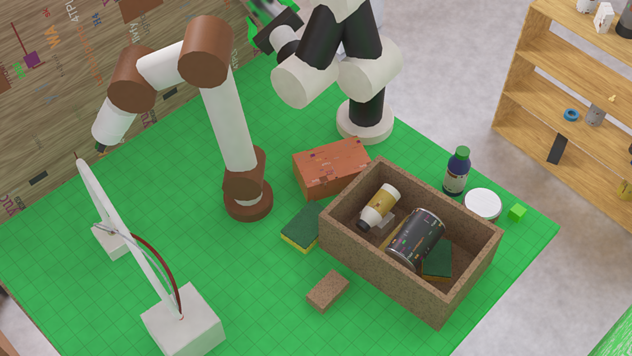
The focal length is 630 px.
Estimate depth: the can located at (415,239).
It's about 119.4 cm away.
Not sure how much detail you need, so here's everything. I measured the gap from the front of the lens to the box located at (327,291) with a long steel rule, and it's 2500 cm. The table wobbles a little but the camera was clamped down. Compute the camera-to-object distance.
About 123.7 cm, going by the photo. Is 2500 cm a typo?
